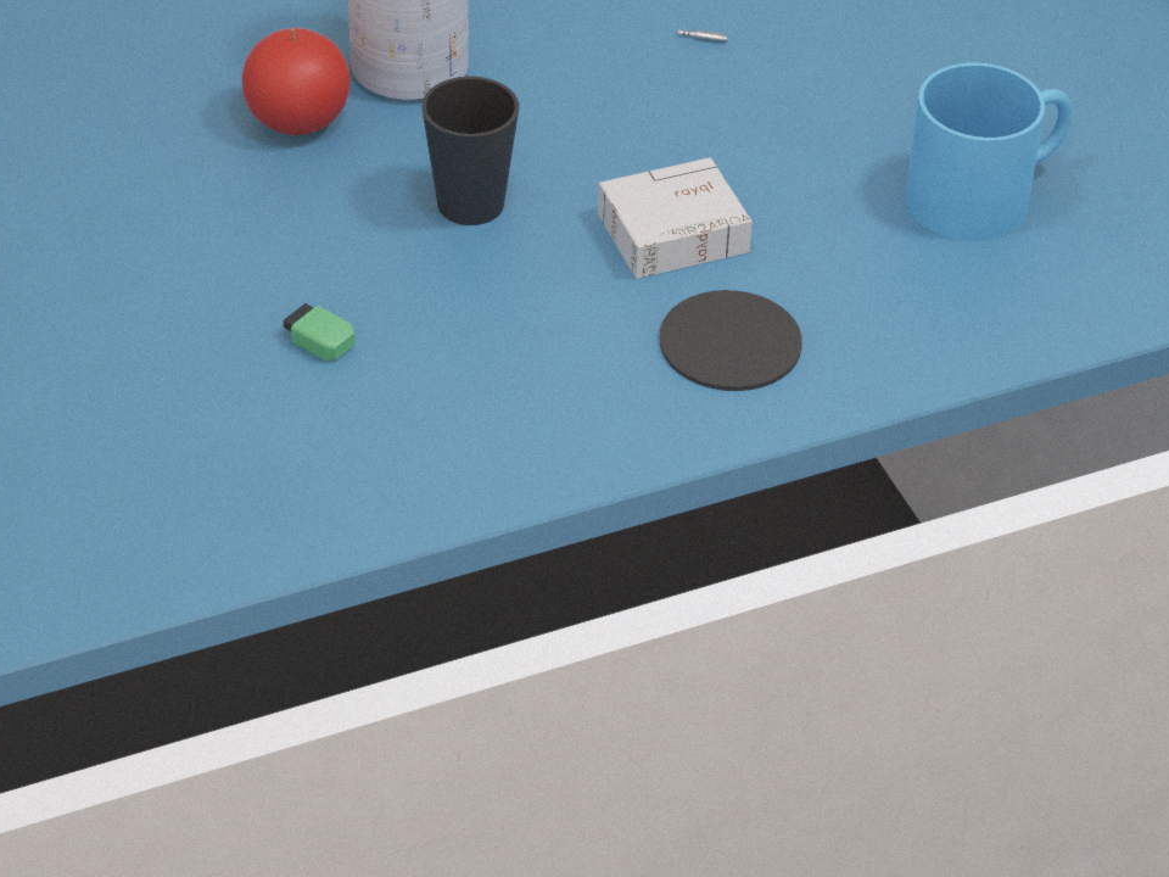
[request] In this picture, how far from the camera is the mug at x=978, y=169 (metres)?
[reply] 1.9m
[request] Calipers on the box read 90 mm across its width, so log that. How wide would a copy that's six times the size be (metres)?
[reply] 0.54m
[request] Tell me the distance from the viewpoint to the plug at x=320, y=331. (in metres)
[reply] 1.83m
